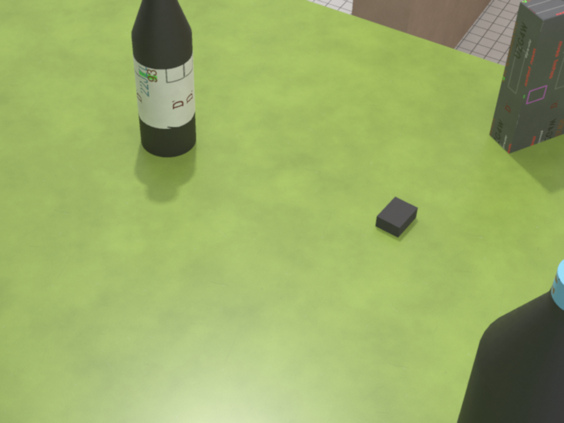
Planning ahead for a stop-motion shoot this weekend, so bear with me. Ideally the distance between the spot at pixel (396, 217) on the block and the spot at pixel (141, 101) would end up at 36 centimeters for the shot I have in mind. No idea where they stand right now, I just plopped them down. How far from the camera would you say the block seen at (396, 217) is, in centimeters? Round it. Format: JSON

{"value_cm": 97}

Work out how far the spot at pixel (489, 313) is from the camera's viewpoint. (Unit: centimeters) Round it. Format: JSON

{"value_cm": 90}

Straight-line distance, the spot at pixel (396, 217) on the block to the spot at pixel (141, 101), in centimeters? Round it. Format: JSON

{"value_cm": 28}

